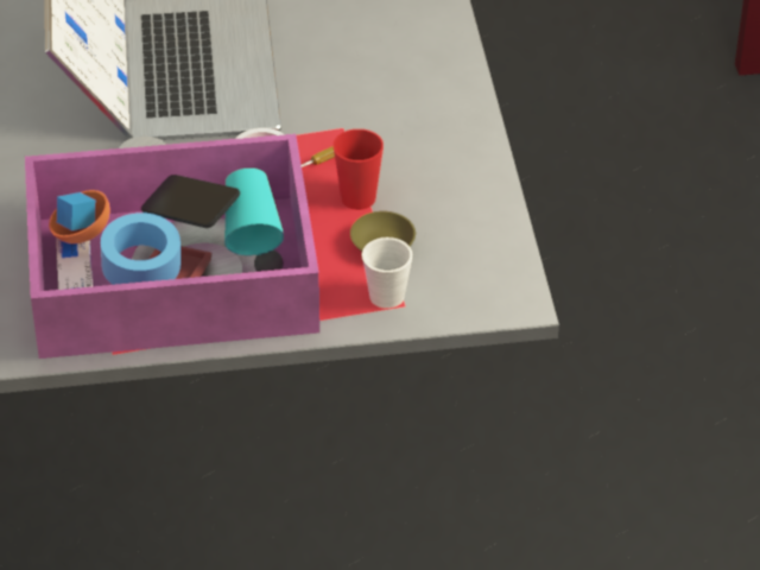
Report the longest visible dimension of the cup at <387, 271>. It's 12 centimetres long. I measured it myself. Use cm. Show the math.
Real size = 12.0 cm (from the question)
Answer: 12.0 cm
